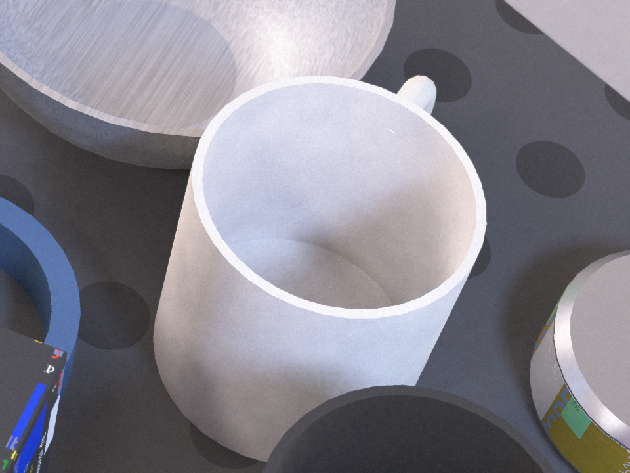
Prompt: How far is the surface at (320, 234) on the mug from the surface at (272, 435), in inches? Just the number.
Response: 3.3

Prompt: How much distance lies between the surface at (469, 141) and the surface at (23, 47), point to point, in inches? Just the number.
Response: 6.5

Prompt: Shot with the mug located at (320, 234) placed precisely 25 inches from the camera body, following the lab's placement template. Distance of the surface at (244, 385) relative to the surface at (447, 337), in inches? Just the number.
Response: 4.1

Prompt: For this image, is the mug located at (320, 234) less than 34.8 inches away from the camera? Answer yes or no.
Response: yes

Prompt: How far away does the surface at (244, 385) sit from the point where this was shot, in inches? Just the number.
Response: 22

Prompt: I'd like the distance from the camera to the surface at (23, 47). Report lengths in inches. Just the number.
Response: 25.9

